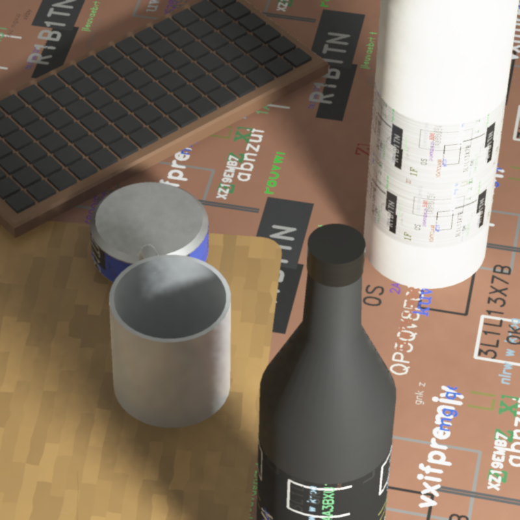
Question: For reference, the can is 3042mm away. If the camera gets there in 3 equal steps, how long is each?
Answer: 1014mm

